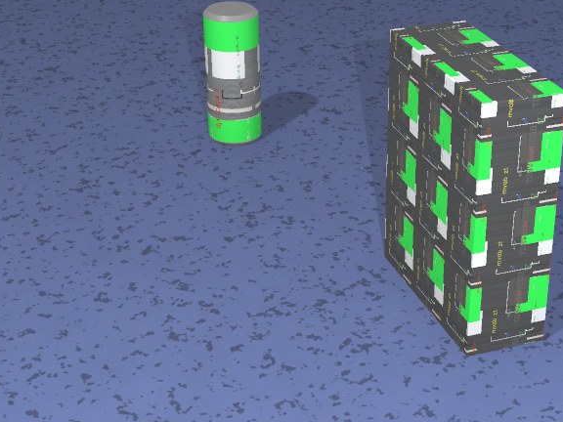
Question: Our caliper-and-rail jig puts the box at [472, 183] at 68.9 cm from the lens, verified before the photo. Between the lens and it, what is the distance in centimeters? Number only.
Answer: 68.9

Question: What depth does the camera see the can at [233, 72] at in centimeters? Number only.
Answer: 98.5

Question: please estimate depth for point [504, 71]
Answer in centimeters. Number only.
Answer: 70.3

